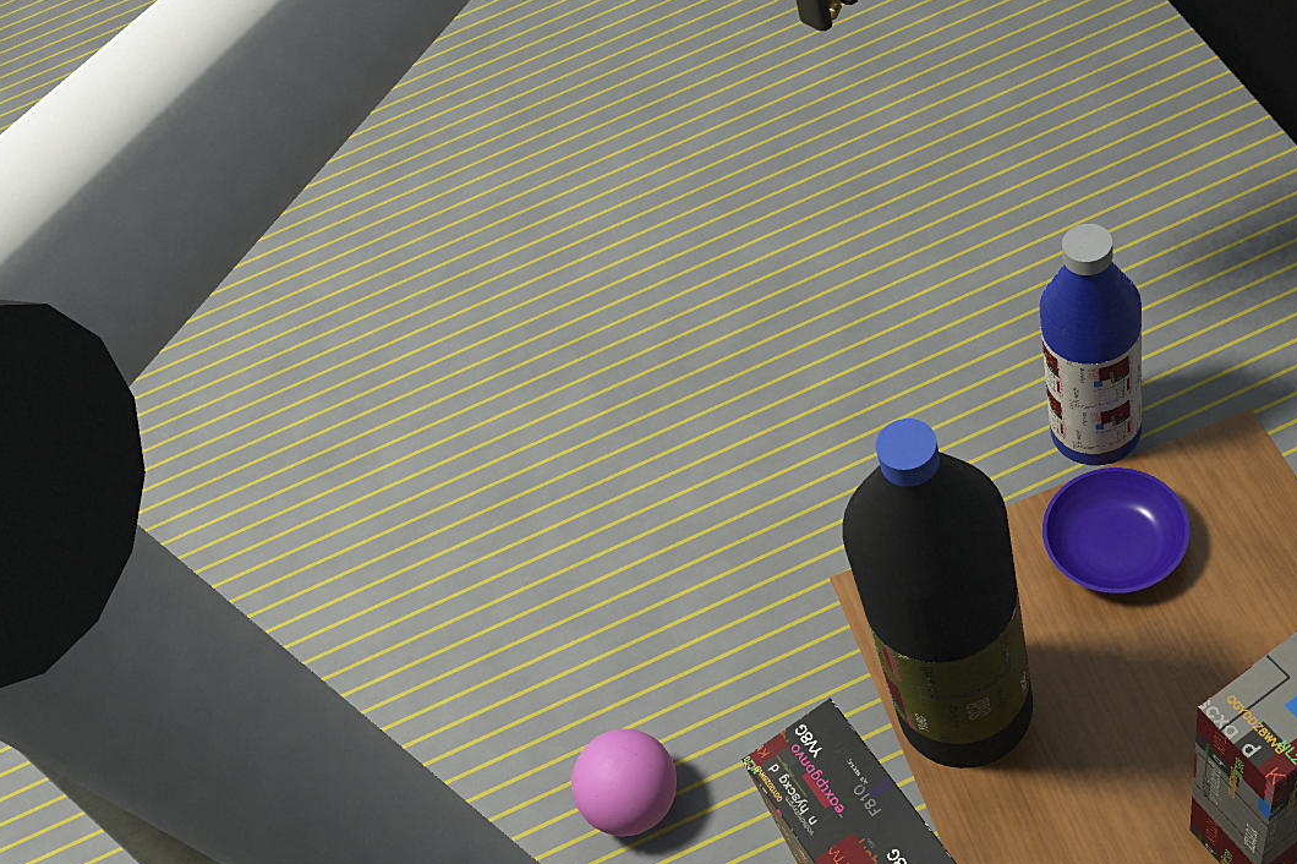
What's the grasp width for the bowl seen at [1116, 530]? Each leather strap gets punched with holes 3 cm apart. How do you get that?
Distance: about 107.1 cm
Endpoints: (1043, 530), (1189, 530)
Span in the image = 1189 - 1043 = 146 px
Focal length: about 1600 px
Actual span = distance * span in the image / focal length = 107.1 * 146 / 1600 = 9.8 cm
